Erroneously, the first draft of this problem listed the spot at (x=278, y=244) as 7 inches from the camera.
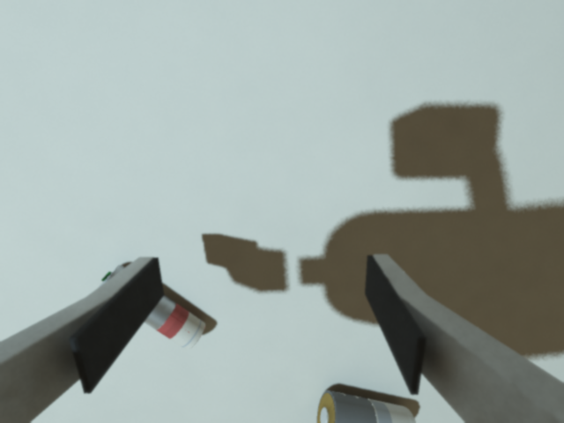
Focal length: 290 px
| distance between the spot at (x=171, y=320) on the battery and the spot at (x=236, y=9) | 5 inches. |
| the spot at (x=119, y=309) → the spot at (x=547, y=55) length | 7 inches. |
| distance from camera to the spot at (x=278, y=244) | 5 inches. |
